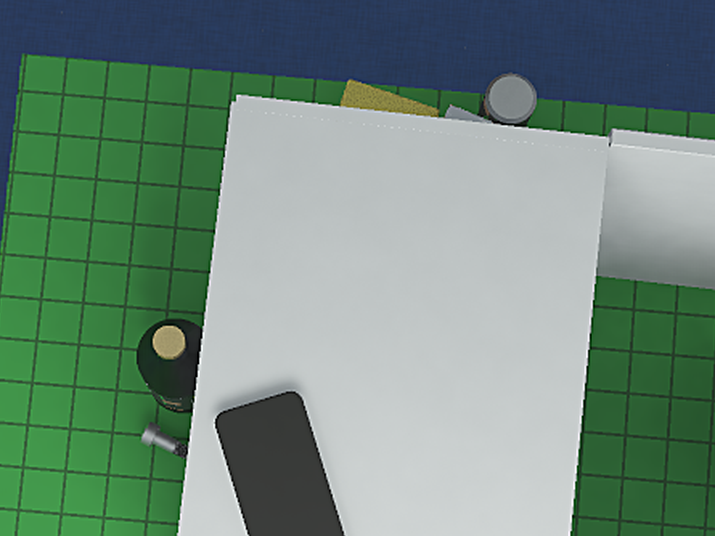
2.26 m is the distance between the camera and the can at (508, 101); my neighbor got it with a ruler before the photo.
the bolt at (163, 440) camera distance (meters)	2.31
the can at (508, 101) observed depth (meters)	2.26
